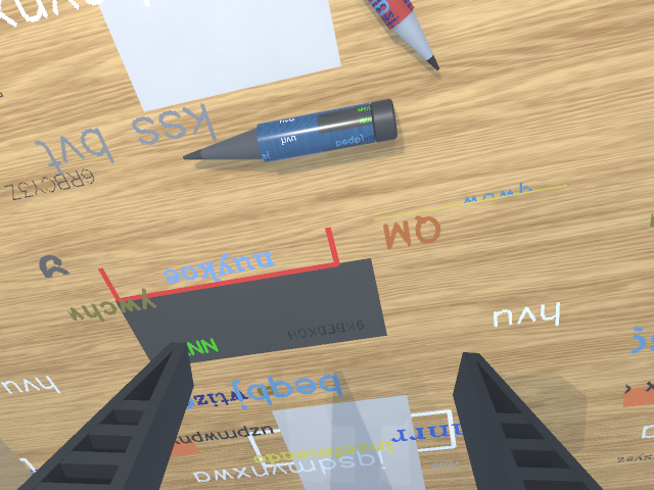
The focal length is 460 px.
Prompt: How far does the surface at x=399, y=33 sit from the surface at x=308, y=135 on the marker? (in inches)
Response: 2.2

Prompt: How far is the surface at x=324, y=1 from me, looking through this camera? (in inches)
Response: 7.6

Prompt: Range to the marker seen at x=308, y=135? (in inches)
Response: 8

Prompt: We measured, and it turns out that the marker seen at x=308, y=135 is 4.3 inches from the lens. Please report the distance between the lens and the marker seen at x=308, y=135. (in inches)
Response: 4.3

